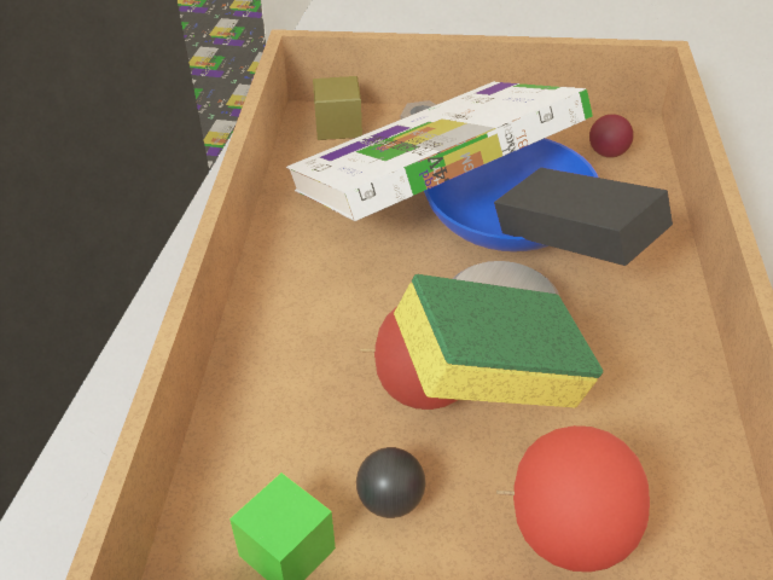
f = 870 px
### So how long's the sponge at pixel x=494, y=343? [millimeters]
121

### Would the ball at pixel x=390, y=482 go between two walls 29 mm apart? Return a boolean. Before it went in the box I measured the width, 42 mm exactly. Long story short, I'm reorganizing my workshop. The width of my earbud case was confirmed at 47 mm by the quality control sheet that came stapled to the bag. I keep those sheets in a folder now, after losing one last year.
False.

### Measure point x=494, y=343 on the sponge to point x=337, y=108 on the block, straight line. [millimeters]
395

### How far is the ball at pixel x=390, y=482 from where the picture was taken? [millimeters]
522

